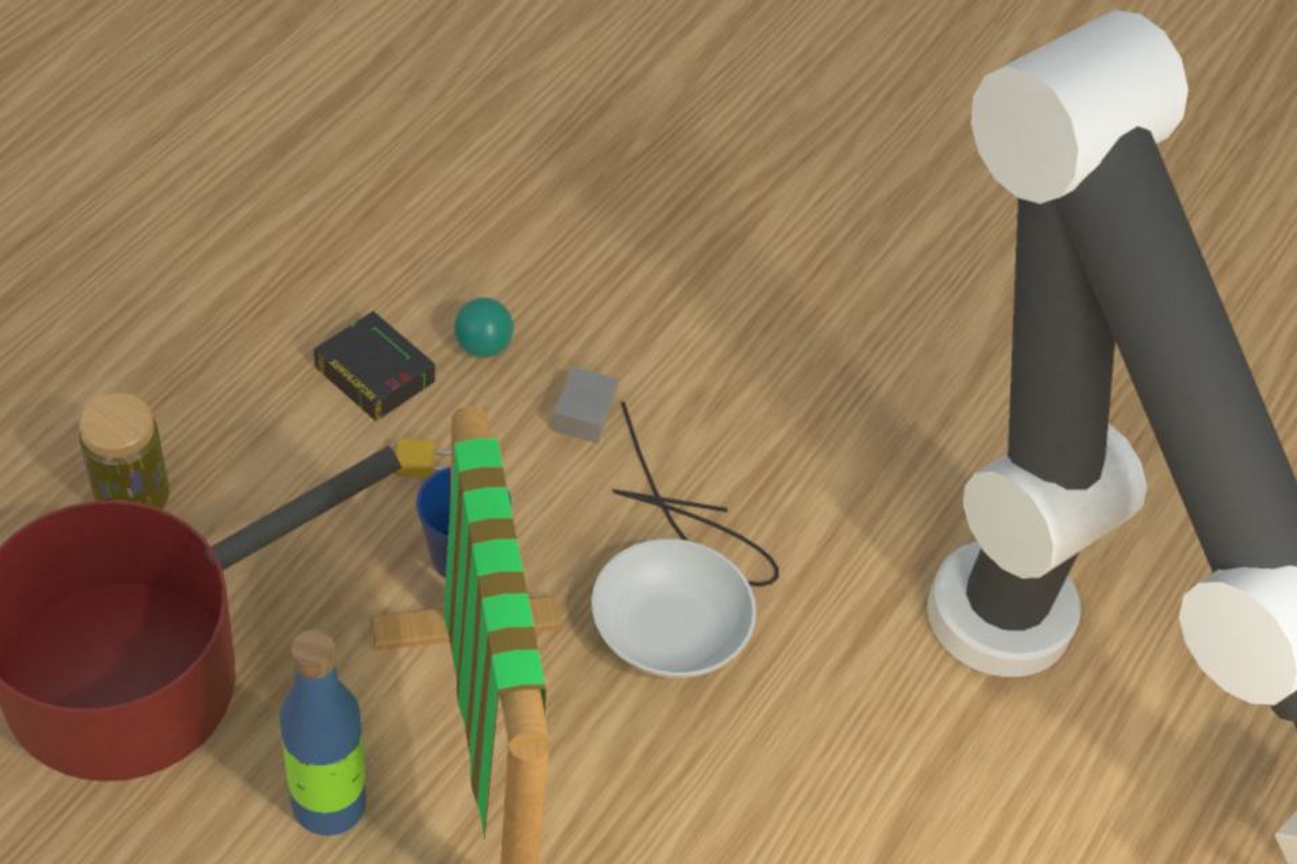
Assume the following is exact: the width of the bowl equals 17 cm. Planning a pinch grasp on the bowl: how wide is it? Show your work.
Physical size = 17.0 cm (as stated)
No estimate is needed, so the answer is 17.0 cm.
